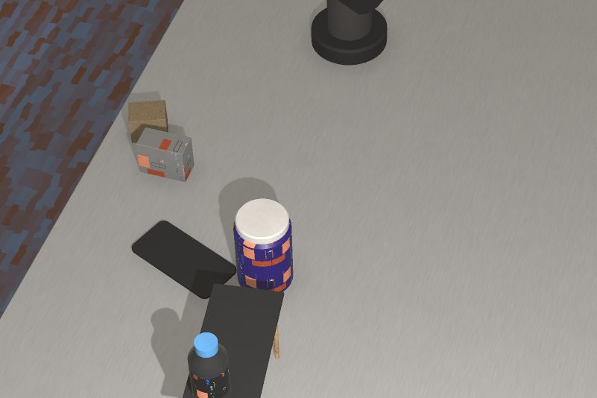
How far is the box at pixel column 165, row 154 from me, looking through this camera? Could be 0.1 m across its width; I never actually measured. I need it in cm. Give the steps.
True span ≈ 9.3 cm
Edges: (136, 148), (193, 161)
Apparent span = √((193 - 136)² + (161 - 148)²) = 58 px
Focal length ≈ 1400 px
Distance from the camera = focal length × true span / apparent span = 1400 × 9.3 / 58 = 224.5 cm
